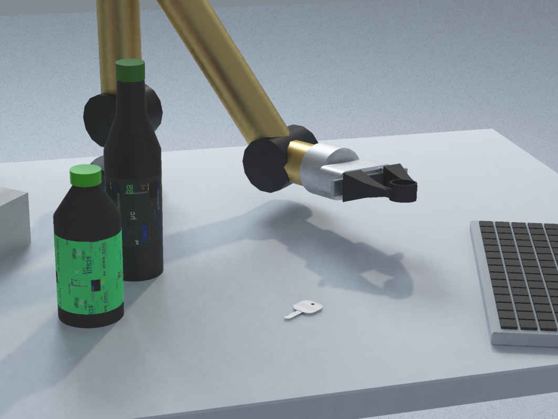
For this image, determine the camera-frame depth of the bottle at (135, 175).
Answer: Looks like 1.3 meters.
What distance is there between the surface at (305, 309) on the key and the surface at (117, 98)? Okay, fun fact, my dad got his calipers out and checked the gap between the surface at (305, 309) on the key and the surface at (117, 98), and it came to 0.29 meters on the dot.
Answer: It's 0.29 meters.
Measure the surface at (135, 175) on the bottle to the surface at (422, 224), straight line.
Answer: It comes to 0.39 meters.
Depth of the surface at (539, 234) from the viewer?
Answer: Depth: 1.46 meters.
